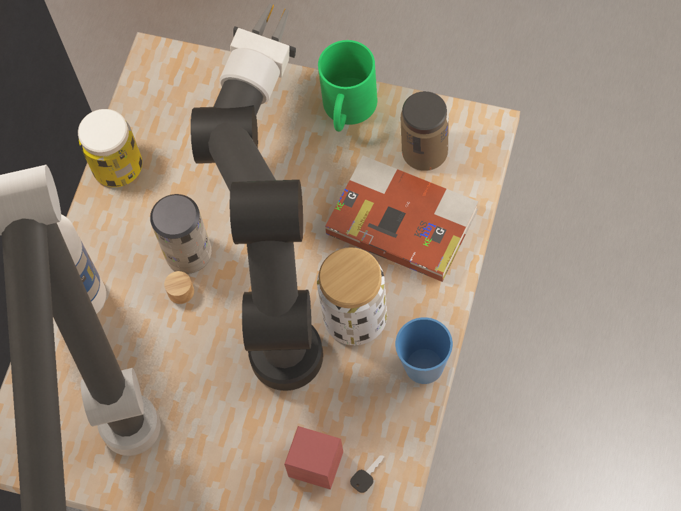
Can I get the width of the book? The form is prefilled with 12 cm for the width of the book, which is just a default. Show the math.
Distance from the camera ≈ 200.6 cm
Opposite edges: (384, 258), (418, 177)
Size in pixels = √((418 - 384)² + (258 - 177)²) = 88 px
Focal length ≈ 1440 px
Physical size = distance from the camera · size in pixels / focal length = 200.6 · 88 / 1440 = 12.3 cm
